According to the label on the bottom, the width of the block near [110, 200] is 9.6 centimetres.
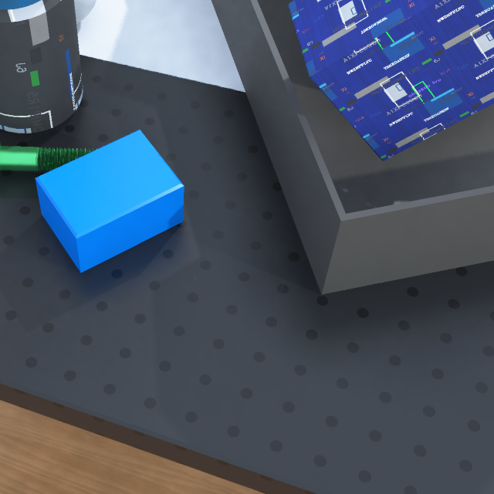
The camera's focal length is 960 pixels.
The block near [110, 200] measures 9.6 centimetres across.
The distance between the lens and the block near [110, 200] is 66.7 centimetres.
